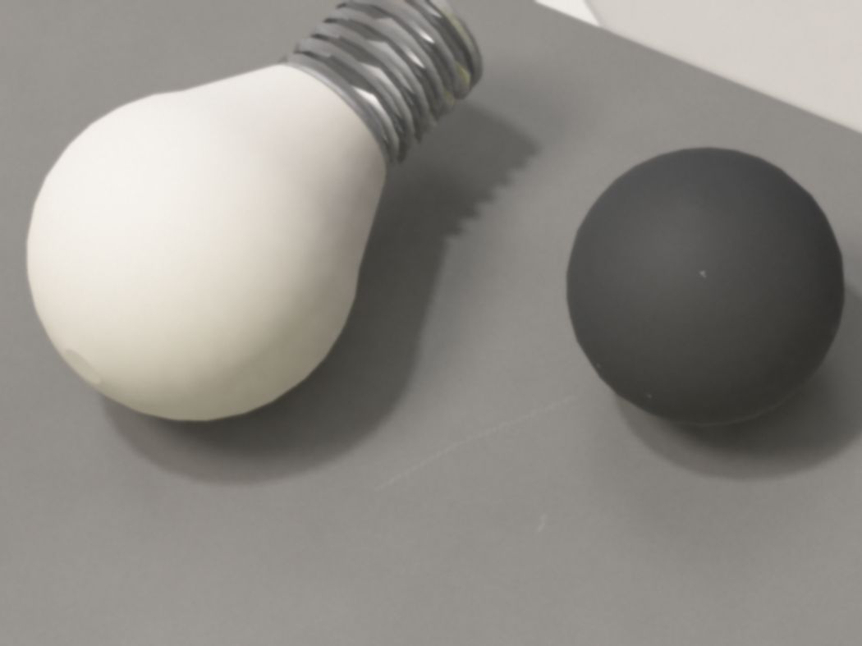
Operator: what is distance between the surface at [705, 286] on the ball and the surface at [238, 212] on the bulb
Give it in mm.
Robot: 70 mm
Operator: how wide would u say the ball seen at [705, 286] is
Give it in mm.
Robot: 42 mm
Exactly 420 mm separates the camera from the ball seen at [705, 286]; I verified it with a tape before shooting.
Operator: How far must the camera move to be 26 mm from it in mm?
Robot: 394 mm
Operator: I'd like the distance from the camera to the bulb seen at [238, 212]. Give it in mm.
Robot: 426 mm
